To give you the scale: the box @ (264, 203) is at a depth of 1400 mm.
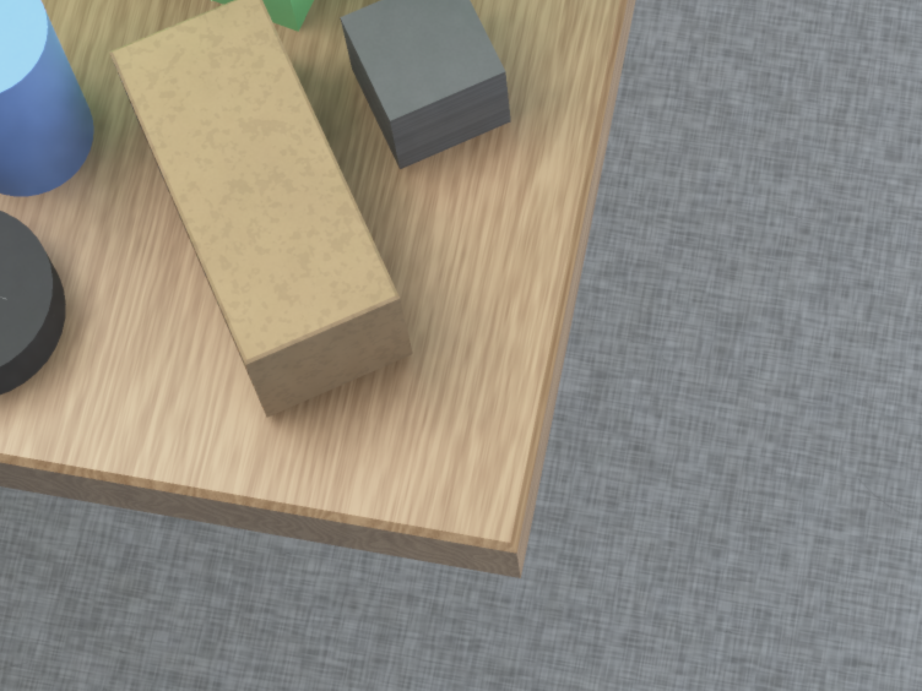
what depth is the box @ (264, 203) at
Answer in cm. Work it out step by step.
Distance ~ 140.0 cm, as given
So the depth is 140.0 cm.
